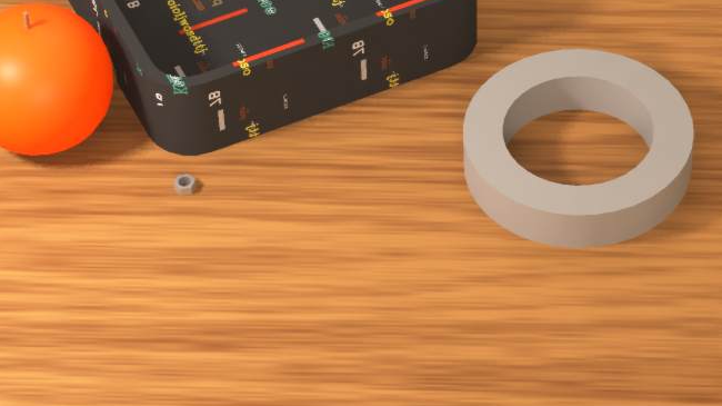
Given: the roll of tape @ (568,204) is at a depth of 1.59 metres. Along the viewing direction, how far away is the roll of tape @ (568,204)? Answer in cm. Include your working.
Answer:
Depth ~ 159.0 cm (as stated)
So the depth is 159.0 cm.
